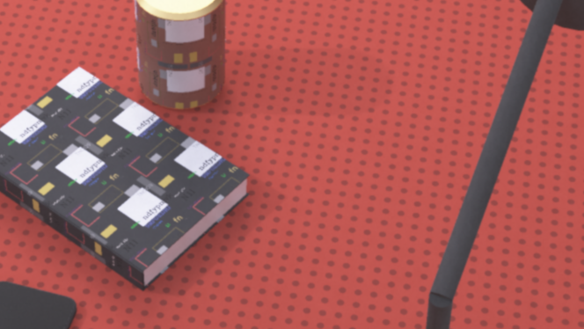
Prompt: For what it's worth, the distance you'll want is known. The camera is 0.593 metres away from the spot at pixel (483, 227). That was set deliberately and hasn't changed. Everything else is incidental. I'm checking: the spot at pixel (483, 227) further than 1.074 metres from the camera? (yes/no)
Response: No.

